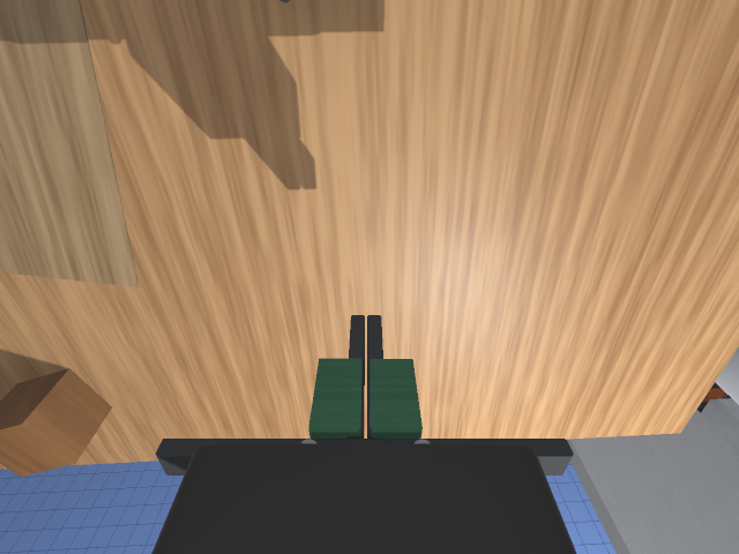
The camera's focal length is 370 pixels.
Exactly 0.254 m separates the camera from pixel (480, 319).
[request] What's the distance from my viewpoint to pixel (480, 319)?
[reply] 0.254 m
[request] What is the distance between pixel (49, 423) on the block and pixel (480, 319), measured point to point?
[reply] About 0.293 m
